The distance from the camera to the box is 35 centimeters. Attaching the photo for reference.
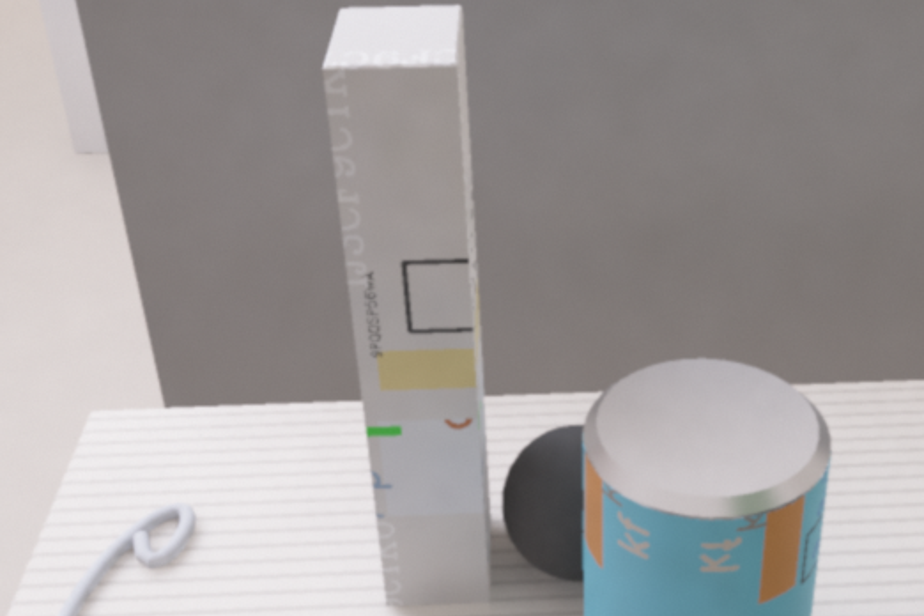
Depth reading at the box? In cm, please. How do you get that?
Distance ≈ 35.0 cm (as stated)
No estimate is needed, so the answer is 35.0 cm.
